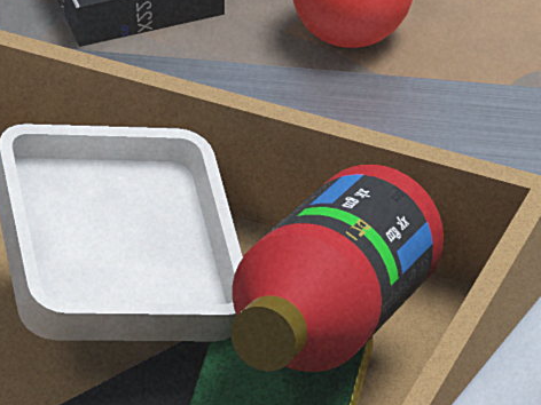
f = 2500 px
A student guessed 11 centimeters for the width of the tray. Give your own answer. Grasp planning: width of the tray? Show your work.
Distance ≈ 118.3 cm
Edge pixels: (2, 232), (235, 232)
Size in the image = 235 - 2 = 233 px
Real size = distance × size in the image / focal length = 118.3 × 233 / 2500 = 11.0 cm
